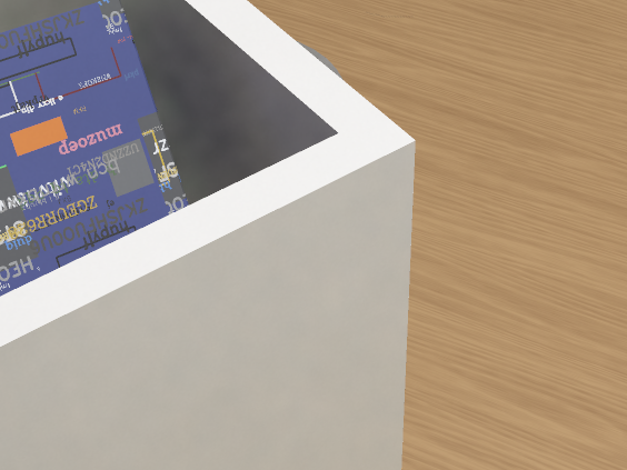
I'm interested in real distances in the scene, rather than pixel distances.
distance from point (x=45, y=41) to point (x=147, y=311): 82 mm
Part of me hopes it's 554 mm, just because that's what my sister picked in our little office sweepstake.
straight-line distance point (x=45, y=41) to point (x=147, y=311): 82 mm
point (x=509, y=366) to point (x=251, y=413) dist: 235 mm
